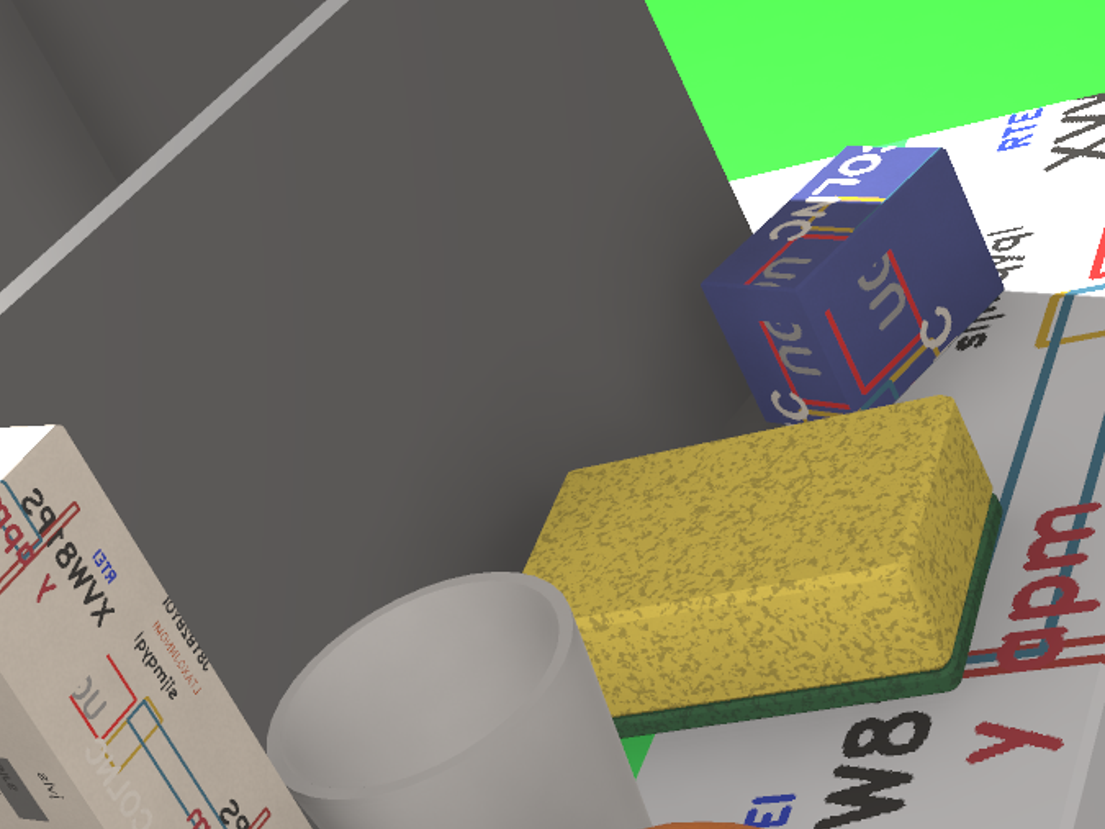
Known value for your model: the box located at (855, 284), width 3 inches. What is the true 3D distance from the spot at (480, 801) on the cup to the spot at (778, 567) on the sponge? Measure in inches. Straight line: 5 inches.
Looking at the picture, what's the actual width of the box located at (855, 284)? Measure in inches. According to the information above, 3 inches.
